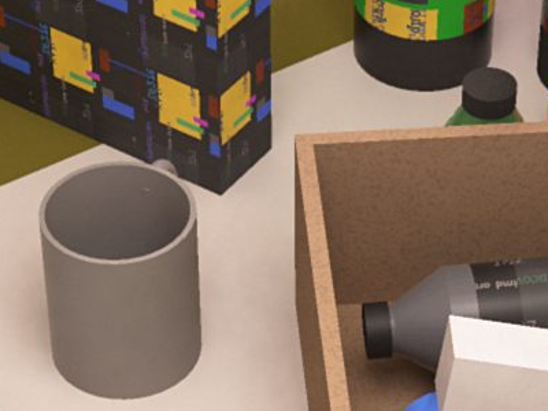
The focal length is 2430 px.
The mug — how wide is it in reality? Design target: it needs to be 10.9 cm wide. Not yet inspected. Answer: Somewhere near 7.9 cm.
